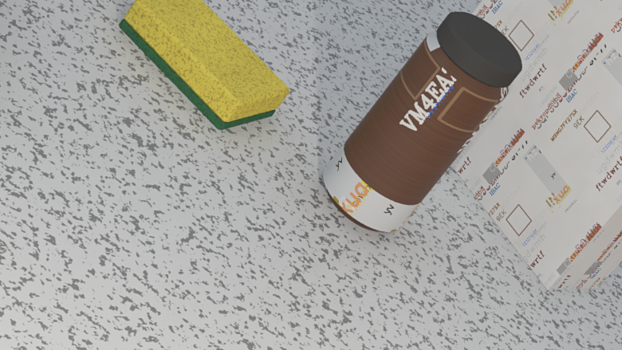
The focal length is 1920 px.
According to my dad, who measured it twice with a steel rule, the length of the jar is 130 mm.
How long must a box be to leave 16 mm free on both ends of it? 162 mm
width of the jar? ~52 mm
